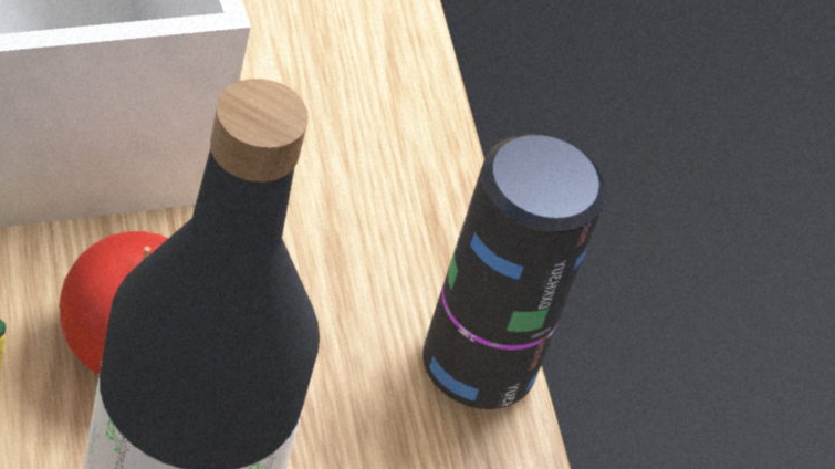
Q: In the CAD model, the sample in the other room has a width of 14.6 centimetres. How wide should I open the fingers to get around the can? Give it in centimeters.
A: About 5.2 centimetres.
